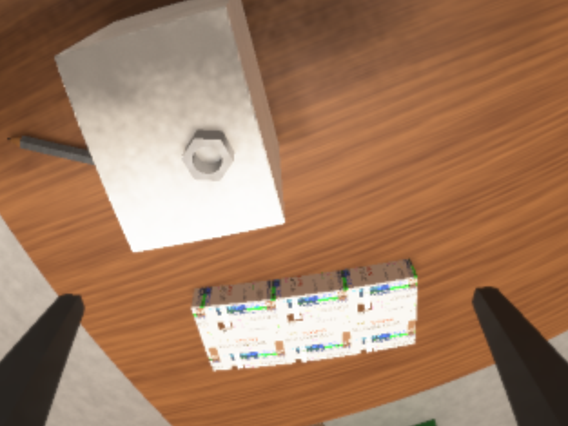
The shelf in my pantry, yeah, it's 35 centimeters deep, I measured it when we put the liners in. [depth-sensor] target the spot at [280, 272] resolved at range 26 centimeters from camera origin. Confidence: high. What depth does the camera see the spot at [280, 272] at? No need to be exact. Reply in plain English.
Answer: 26 centimeters.
